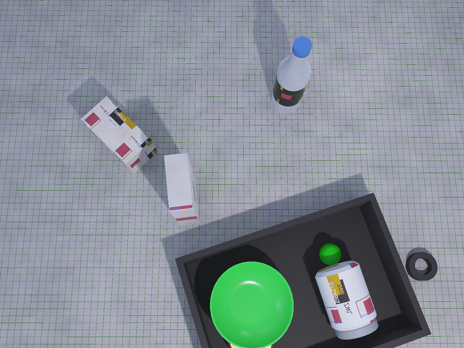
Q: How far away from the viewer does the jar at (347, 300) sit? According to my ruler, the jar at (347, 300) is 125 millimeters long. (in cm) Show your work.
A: True size ≈ 12.5 cm (from the question)
Edges: (335, 264), (359, 337)
Apparent size = √((359 - 335)² + (337 - 264)²) = 77 px
Focal length ≈ 470 px
Distance = focal length · true size / apparent size = 470 · 12.5 / 77 = 76.3 cm
